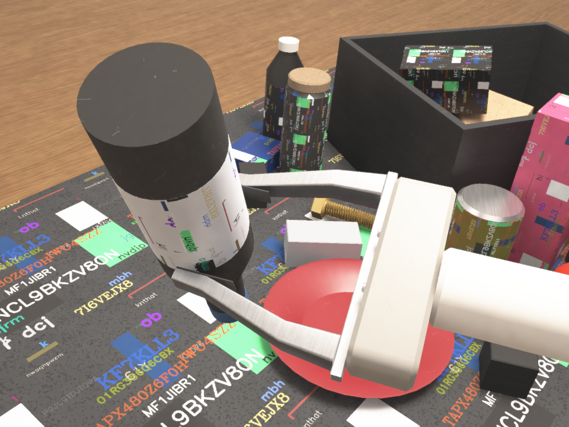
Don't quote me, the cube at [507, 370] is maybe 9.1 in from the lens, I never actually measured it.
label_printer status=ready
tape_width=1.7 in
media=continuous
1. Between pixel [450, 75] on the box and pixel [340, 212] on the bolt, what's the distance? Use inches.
9.7 in
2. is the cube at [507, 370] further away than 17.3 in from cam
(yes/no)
yes
